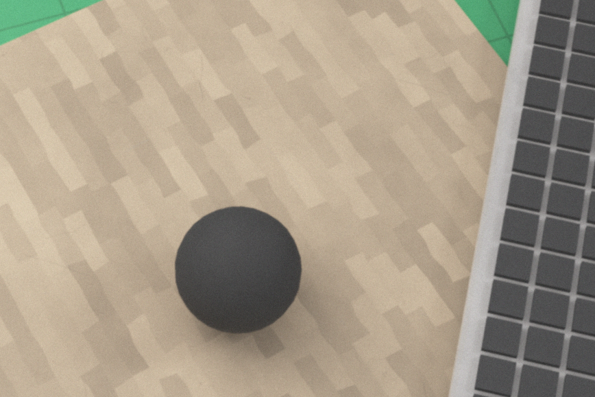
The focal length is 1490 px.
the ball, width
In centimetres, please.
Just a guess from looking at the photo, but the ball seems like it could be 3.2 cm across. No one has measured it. 5.5 cm
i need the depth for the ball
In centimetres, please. 63.6 cm
